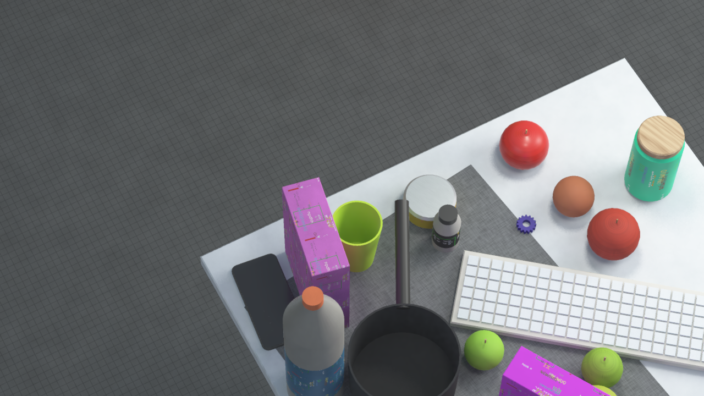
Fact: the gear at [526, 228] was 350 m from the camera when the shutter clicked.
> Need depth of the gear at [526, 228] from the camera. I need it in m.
It looks closer to 3.1 m, so I'd double-check that 350 m.
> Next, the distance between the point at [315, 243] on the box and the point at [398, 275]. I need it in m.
0.17 m
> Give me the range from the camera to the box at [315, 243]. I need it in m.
2.86 m
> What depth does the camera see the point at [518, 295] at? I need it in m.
3.03 m
